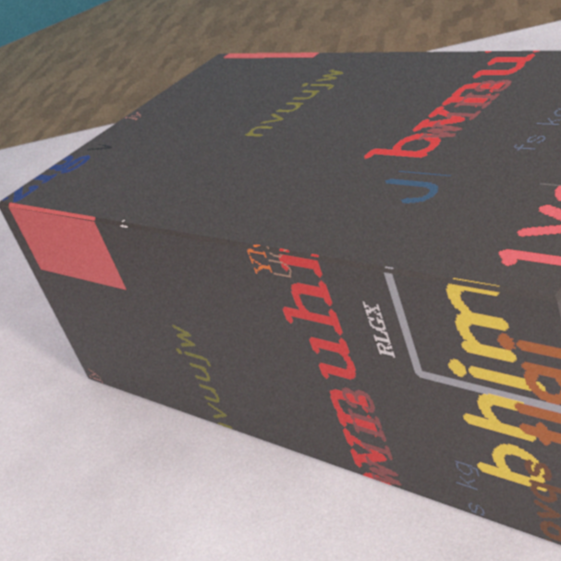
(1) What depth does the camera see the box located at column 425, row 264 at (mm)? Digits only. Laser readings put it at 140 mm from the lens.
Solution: 140
